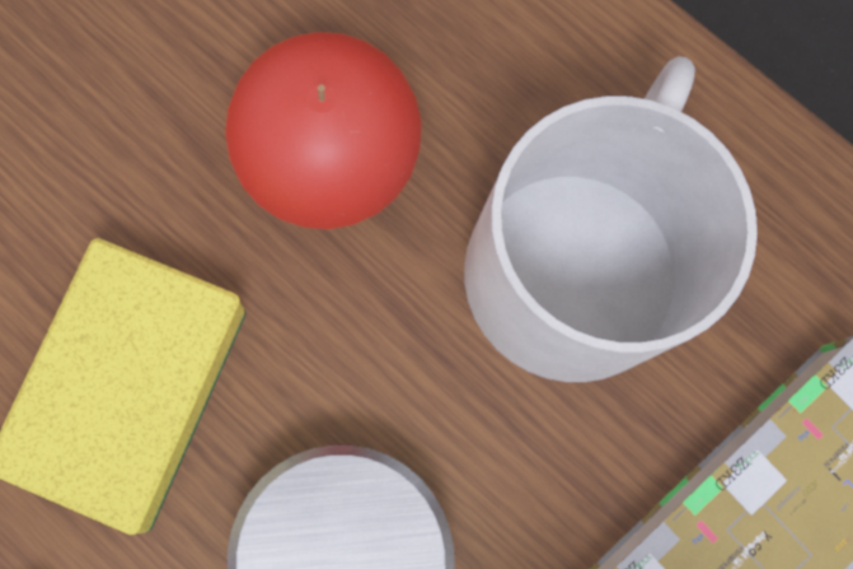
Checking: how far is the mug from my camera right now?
Approximately 45.3 cm.
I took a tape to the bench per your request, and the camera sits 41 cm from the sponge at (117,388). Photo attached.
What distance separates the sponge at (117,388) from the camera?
41 cm.
